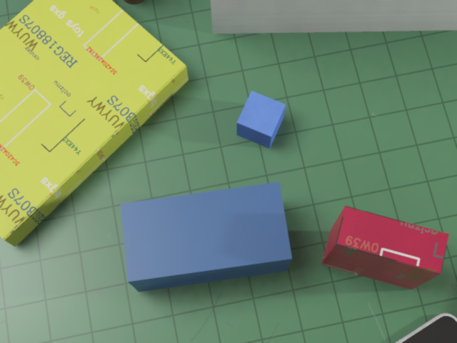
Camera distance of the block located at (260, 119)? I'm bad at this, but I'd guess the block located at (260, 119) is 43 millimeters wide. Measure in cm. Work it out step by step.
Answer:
True size ≈ 3.2 cm
Edge pixels: (242, 111), (279, 127)
Apparent size = √((279 − 242)² + (127 − 111)²) = 40 px
Focal length ≈ 710 px
Depth = focal length × true size ÷ apparent size = 710 × 3.2 ÷ 40 = 56.8 cm
